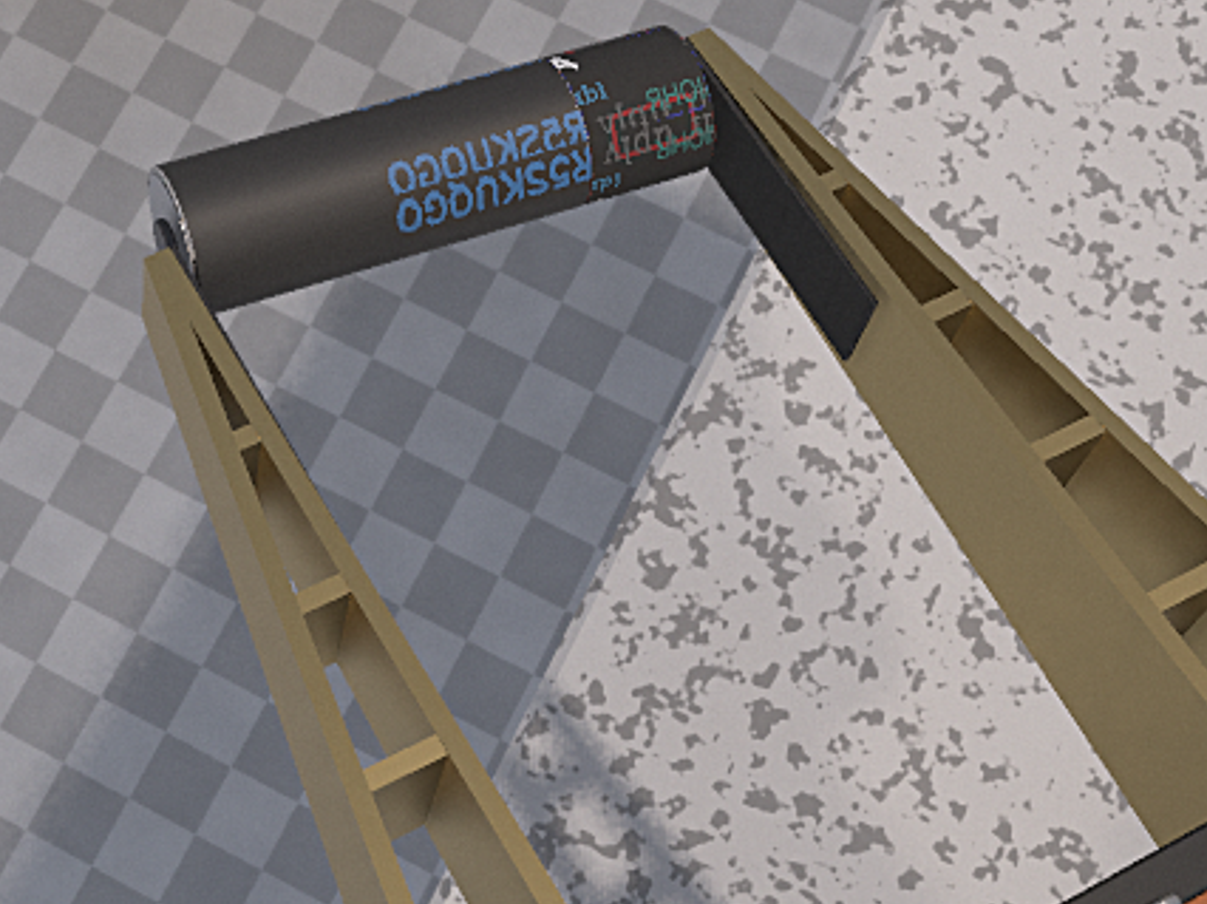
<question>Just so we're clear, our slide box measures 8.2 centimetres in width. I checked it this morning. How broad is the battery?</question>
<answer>roughly 1.8 centimetres</answer>
